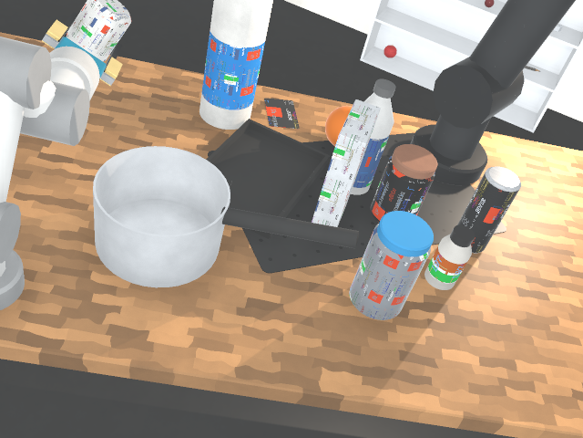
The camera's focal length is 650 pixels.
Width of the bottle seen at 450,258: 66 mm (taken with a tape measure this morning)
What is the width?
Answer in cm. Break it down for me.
Real span ≈ 6.6 cm, as given
There's nothing to calculate: the width is 6.6 cm.
